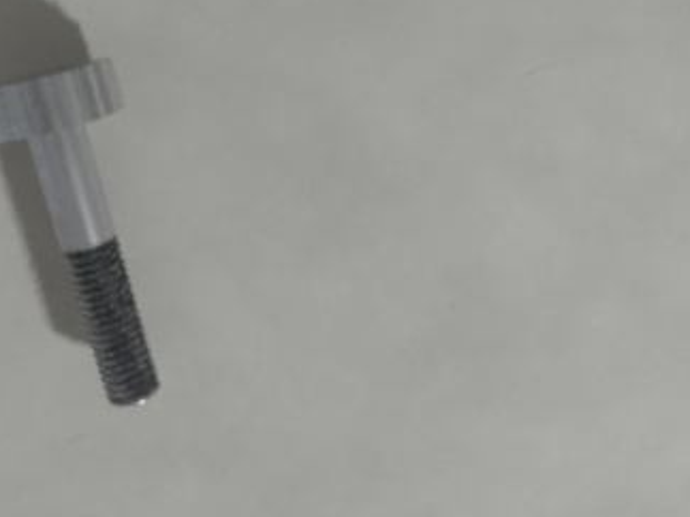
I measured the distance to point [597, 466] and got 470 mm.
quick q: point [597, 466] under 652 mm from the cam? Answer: Yep
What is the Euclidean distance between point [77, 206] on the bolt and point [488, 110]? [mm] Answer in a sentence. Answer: I get 184 mm.
